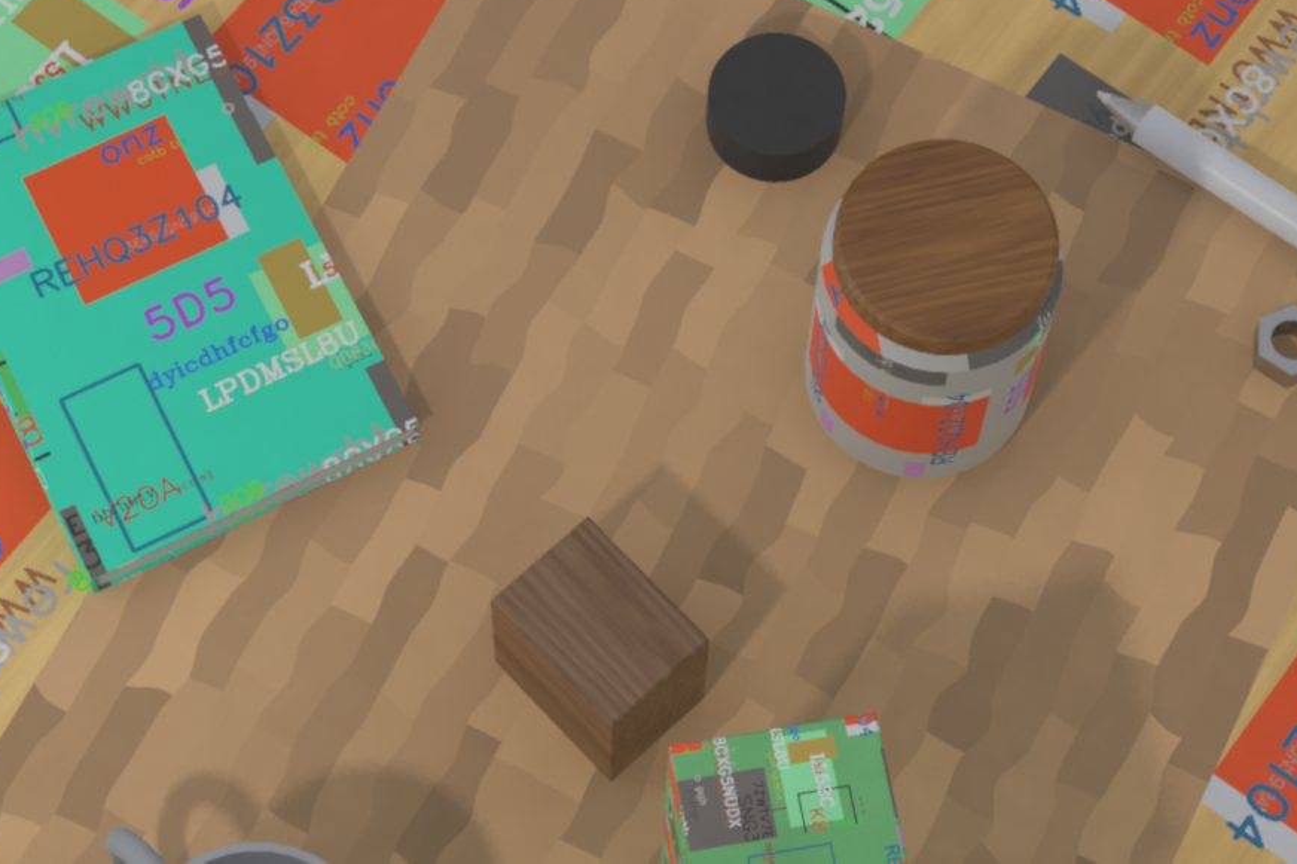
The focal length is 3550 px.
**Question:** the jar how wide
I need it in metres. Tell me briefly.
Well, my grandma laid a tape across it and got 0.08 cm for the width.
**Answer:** About 0.08 m, going by the photo. Is 0.08 cm a typo?

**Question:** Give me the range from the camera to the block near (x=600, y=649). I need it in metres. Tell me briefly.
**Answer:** I'd estimate 1.25 m.

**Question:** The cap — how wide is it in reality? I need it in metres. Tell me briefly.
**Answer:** The cap: about 0.05 m.

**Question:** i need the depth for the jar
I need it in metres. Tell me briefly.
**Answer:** 1.24 m or so.

